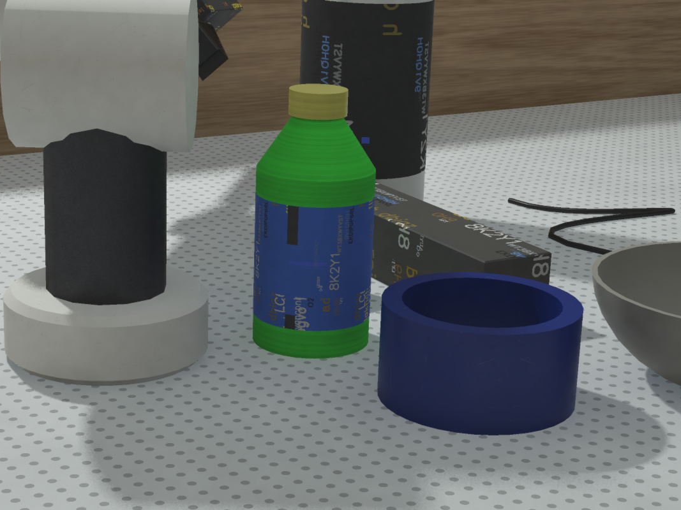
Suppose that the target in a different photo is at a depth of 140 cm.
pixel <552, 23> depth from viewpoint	145 cm.
